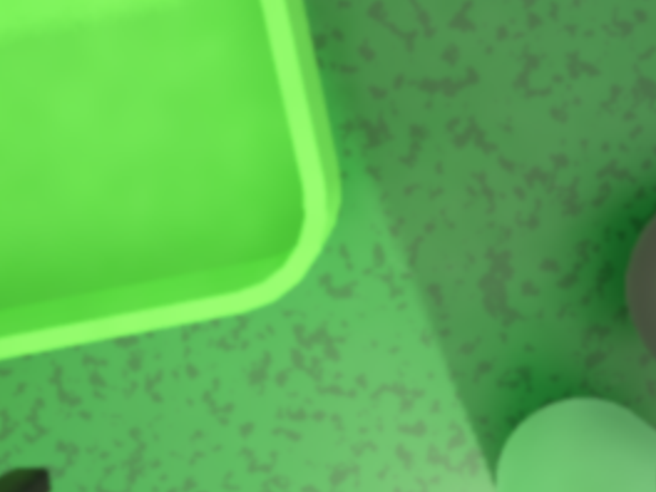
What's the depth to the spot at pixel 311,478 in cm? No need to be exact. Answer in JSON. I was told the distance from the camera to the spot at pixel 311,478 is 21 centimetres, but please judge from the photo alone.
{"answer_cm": 23}
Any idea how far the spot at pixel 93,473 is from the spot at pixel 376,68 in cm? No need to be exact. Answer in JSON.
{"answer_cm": 18}
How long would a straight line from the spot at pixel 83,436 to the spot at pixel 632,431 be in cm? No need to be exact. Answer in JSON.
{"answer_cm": 19}
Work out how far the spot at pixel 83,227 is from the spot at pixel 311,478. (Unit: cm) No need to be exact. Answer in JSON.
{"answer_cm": 12}
